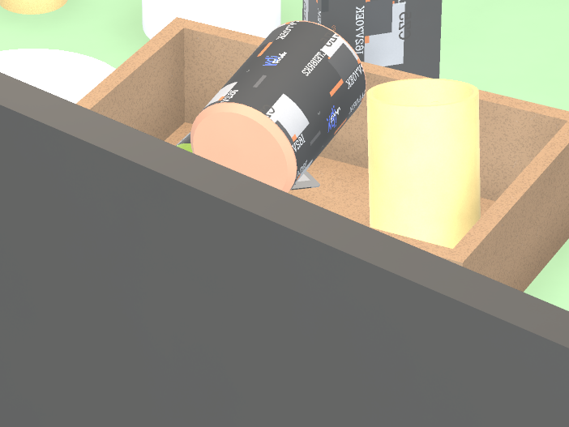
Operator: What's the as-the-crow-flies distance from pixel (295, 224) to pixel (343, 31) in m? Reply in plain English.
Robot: Approximately 0.97m.
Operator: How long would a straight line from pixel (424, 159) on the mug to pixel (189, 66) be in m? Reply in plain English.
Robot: I get 0.26m.
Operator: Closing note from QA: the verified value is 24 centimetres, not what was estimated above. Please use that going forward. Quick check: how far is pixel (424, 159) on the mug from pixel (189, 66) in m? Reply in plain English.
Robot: 0.24m
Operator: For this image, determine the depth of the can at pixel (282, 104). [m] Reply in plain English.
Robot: The depth is 1.93m.
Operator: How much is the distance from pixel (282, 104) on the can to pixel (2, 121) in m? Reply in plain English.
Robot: Straight line: 0.69m.
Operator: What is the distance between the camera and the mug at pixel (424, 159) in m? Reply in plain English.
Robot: The camera is 1.9m from the mug at pixel (424, 159).
